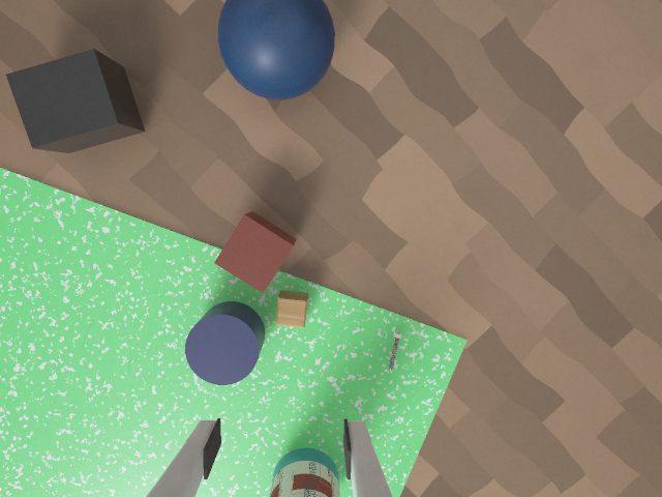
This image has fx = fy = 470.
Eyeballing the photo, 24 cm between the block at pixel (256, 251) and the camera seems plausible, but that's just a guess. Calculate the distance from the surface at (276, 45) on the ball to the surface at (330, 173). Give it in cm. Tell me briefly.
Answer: About 9 centimeters apart.
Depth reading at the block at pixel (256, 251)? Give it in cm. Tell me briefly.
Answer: Roughly 26.7 centimeters from the viewpoint.
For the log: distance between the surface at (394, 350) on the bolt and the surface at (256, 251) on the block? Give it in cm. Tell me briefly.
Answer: 11.4 centimeters
